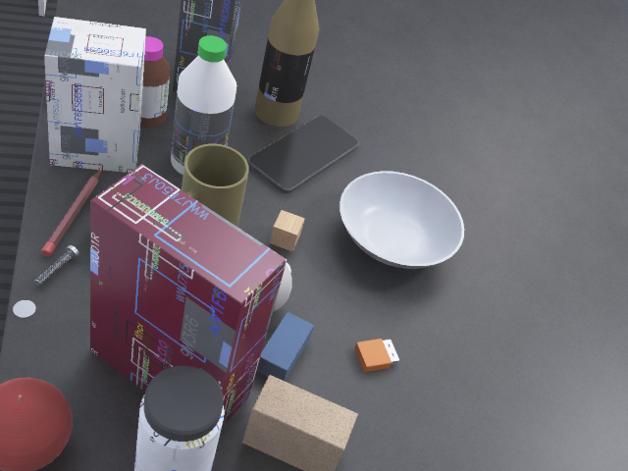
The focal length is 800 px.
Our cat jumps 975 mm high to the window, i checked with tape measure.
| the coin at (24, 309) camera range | 795 mm. |
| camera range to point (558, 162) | 1136 mm. |
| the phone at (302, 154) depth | 1024 mm. |
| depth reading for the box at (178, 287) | 627 mm. |
